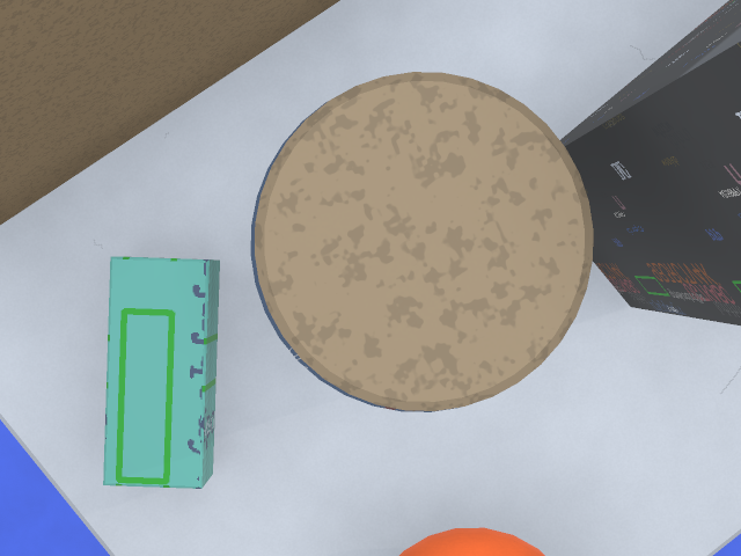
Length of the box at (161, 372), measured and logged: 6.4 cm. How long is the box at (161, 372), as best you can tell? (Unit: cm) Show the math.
True size = 6.4 cm (your figure)
There's nothing to calculate: the length is 6.4 cm.
